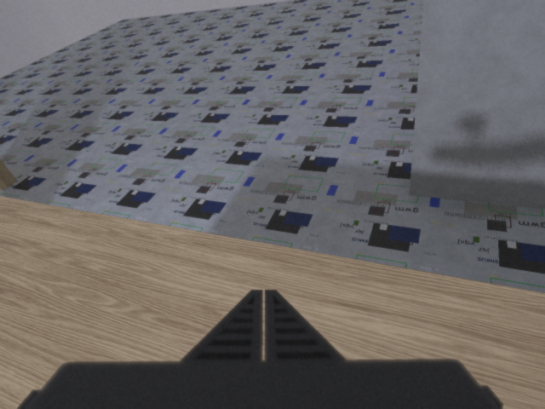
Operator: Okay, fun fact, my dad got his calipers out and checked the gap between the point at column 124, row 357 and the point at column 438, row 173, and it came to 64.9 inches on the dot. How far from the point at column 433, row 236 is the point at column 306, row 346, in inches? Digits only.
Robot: 65.4
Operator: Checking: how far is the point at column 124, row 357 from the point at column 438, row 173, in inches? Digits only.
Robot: 64.9
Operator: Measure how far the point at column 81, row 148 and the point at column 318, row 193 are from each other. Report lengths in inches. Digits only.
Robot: 83.2
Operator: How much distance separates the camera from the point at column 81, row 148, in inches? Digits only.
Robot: 117.8
